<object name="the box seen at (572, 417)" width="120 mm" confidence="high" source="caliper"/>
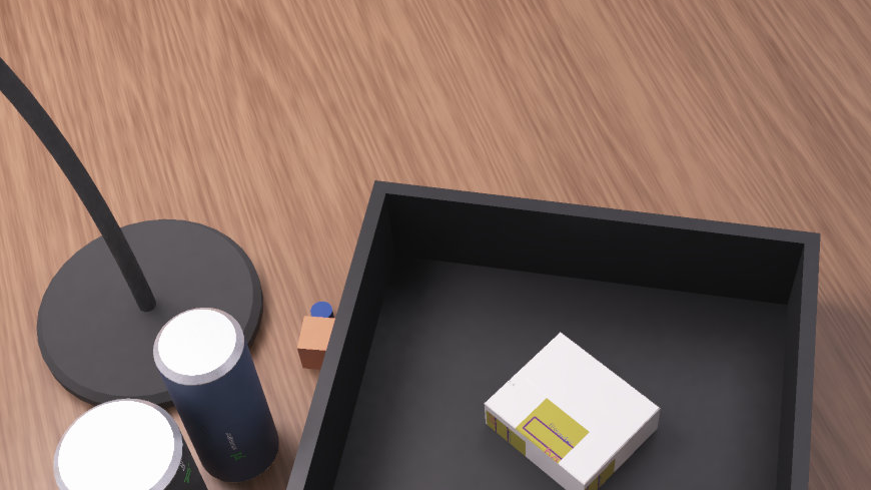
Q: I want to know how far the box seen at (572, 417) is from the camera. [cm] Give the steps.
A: Real size ≈ 12.0 cm (your figure)
Edges: (519, 371), (625, 459)
Size in the image = √((625 - 519)² + (459 - 371)²) = 138 px
Focal length ≈ 1330 px
Distance from the camera = focal length × real size / size in the image = 1330 × 12.0 / 138 = 115.7 cm
